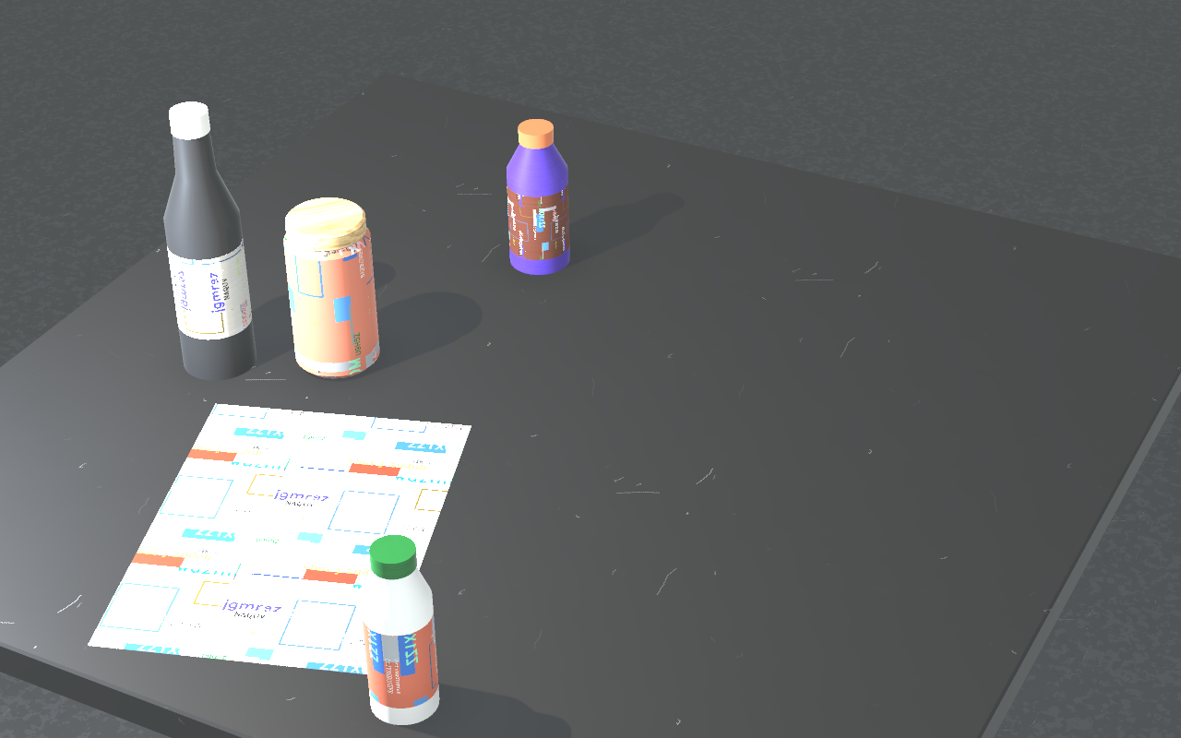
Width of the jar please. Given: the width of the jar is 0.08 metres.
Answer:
0.08 metres
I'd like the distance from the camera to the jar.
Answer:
2.13 metres
